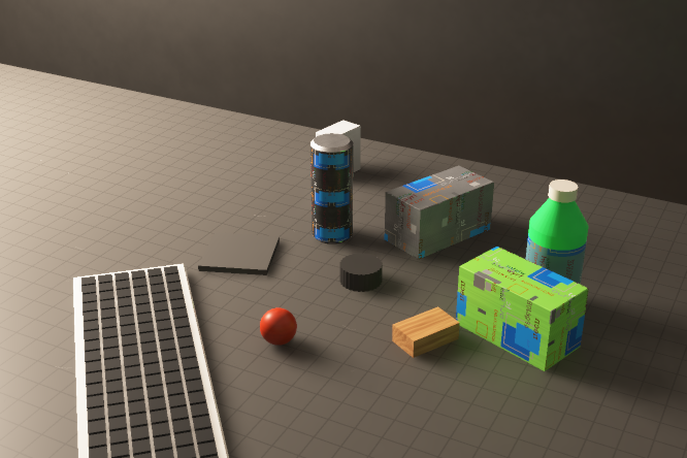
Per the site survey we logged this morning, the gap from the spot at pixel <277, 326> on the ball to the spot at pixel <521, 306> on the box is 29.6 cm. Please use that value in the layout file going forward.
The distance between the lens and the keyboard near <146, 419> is 104.3 cm.
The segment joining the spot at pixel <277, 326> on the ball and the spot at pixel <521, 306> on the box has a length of 29.6 cm.
